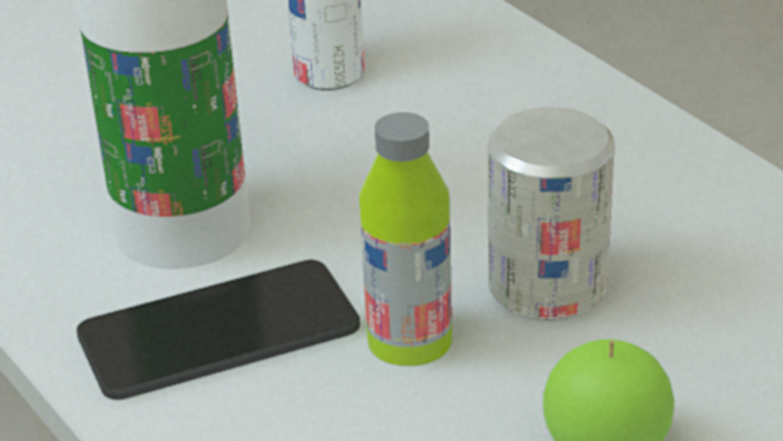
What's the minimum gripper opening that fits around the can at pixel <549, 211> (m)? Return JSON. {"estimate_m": 0.072}
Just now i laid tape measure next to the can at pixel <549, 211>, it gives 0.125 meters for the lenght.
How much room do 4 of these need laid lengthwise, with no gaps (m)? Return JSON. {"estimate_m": 0.5}
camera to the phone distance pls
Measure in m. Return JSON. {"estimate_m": 1.013}
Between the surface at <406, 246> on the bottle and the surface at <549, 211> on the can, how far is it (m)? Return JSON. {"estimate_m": 0.089}
